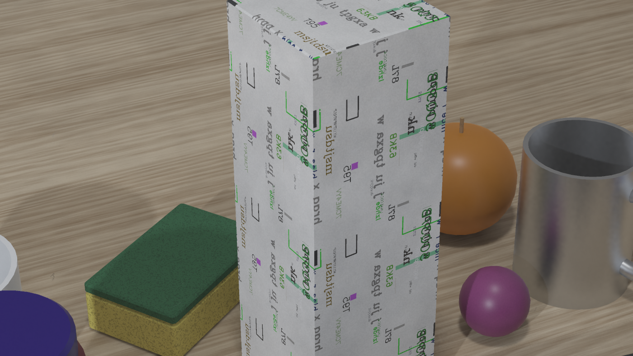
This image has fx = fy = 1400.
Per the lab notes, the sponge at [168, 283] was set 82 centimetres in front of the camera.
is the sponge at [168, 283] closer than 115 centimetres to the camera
yep
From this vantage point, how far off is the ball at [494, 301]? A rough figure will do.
80 centimetres
